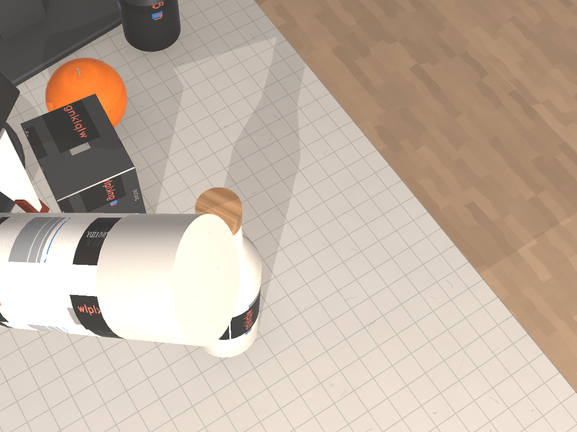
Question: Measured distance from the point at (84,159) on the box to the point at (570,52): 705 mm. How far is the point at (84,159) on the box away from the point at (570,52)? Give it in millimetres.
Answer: 705

